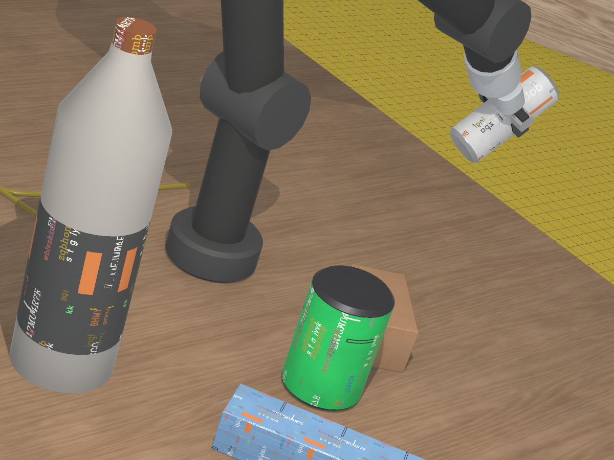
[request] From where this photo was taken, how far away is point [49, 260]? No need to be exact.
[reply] 102 centimeters
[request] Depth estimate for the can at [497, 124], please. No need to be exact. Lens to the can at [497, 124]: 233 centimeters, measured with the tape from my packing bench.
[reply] 233 centimeters
